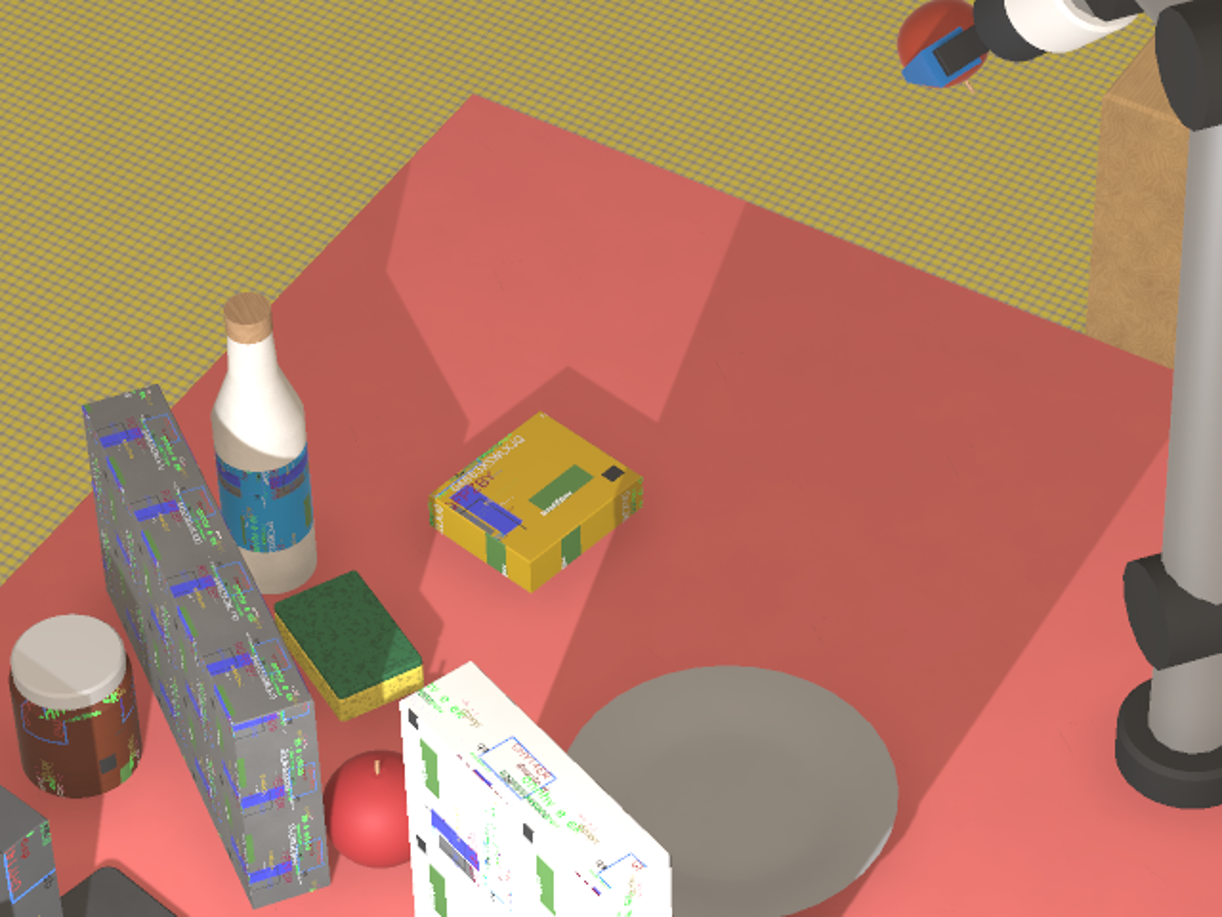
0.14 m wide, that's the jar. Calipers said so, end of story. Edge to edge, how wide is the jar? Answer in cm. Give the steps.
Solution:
Physical size = 14.0 cm (as stated)
No estimate is needed, so the answer is 14.0 cm.
